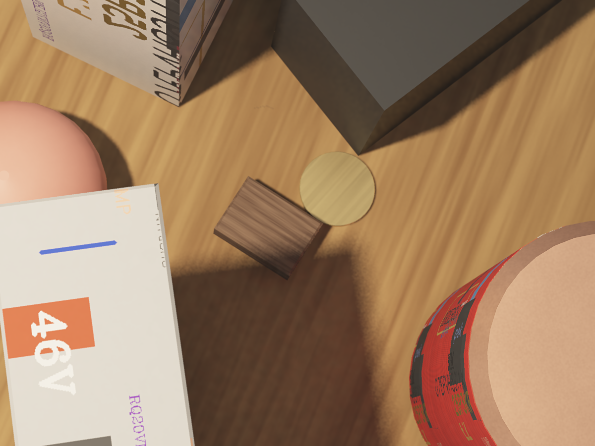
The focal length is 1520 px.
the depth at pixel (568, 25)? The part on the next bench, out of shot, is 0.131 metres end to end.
~0.519 metres
